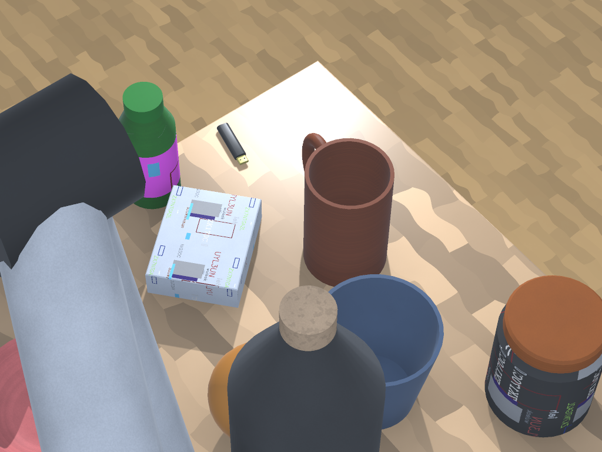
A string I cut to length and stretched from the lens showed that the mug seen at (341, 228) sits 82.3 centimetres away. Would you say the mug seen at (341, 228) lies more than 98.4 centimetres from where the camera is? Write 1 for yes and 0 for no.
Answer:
0
